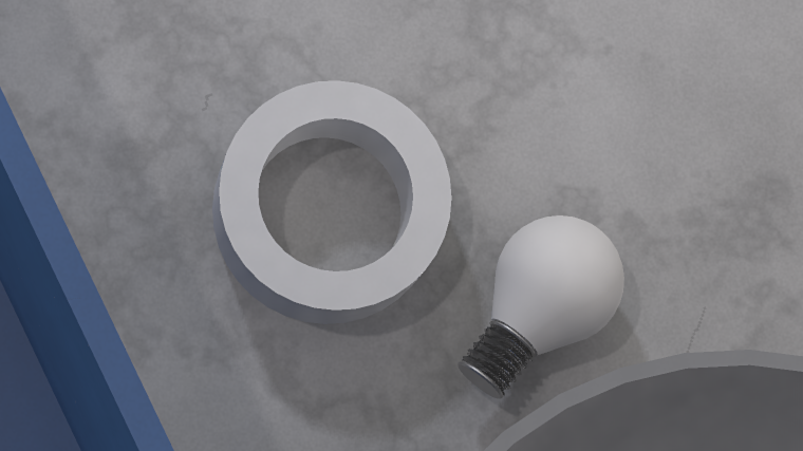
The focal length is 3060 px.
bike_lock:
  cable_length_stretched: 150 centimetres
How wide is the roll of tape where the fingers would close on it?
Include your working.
Distance ≈ 63.2 cm
Endpoints: (244, 287), (416, 115)
Size in the image = √((416 - 244)² + (287 - 115)²) = 243 px
Real size = distance × size in the image / focal length = 63.2 × 243 / 3060 = 5.0 cm
